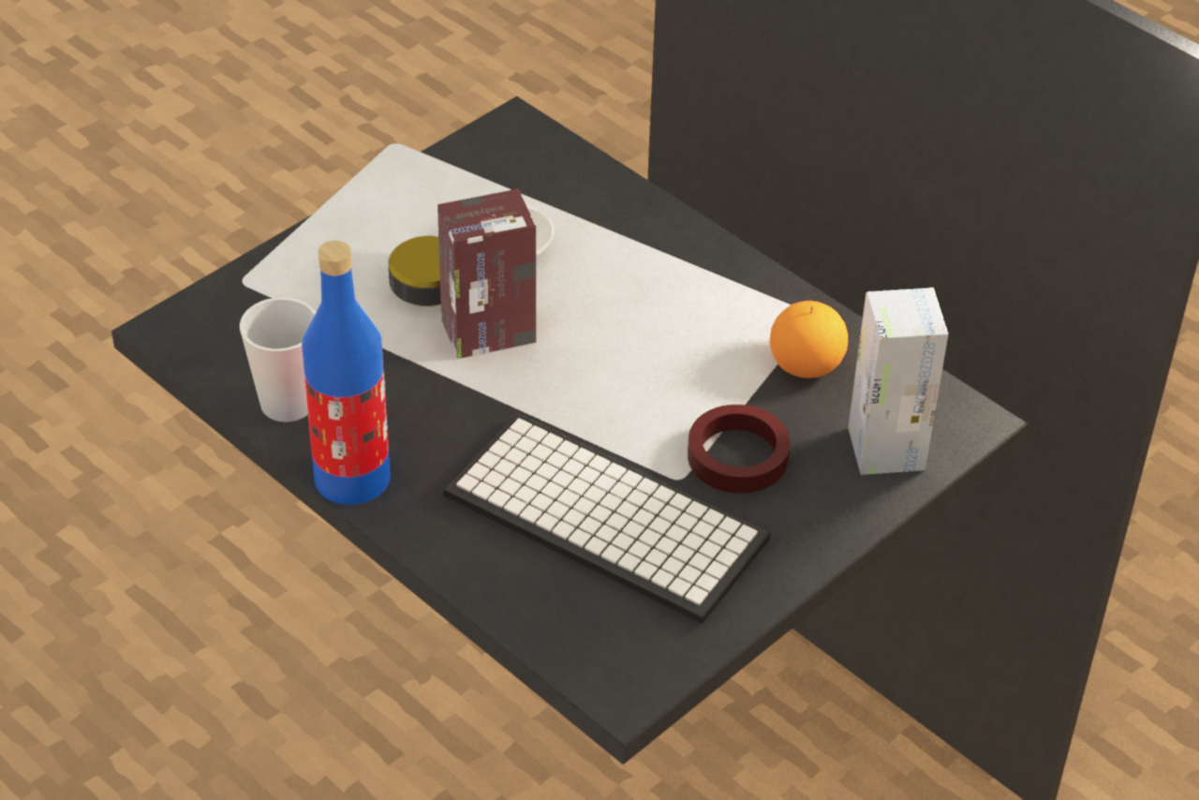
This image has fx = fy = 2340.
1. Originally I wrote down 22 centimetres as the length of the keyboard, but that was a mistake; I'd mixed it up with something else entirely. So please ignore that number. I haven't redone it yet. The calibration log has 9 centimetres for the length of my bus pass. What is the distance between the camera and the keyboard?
231 centimetres
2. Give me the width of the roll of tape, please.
10 centimetres
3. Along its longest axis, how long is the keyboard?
30 centimetres
